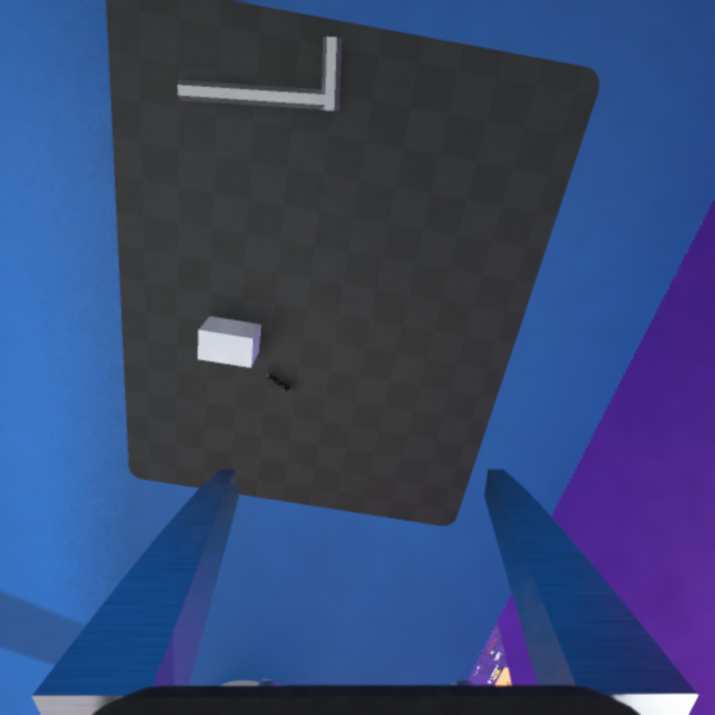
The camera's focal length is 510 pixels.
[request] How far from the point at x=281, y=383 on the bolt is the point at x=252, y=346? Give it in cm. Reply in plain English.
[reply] approx 4.3 cm
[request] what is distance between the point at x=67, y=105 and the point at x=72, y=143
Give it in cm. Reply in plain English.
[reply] Estimated: 2 cm.
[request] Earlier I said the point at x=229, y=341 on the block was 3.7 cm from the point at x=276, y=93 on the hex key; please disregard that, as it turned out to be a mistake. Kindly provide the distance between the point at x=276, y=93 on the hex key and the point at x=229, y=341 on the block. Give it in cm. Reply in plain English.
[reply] Close to 14.2 cm.
